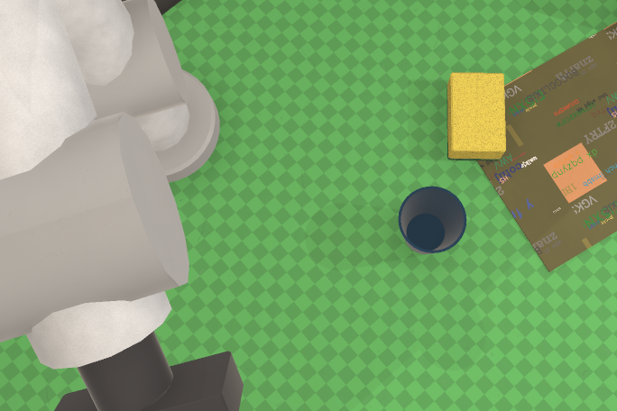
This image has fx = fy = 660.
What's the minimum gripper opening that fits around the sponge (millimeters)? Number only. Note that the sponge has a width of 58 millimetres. 58
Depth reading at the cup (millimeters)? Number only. 691
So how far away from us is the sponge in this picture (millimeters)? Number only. 679
